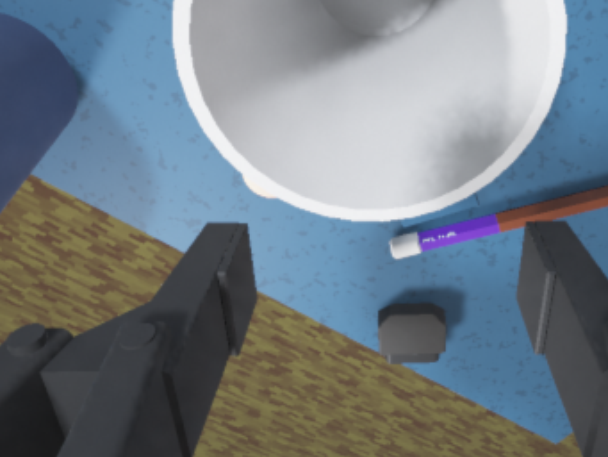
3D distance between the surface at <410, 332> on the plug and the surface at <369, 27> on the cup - 15 cm
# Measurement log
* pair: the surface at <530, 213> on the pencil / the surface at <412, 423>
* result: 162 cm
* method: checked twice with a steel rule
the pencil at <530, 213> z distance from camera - 21 cm
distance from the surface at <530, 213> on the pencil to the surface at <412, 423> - 162 cm
